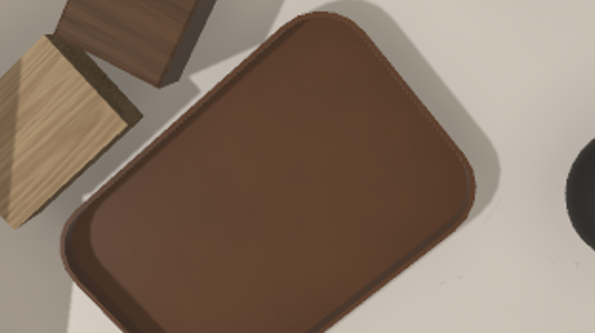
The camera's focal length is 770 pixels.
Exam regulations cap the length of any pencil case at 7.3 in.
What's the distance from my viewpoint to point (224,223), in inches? 15.5 in
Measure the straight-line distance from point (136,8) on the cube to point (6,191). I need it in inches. 4.3 in
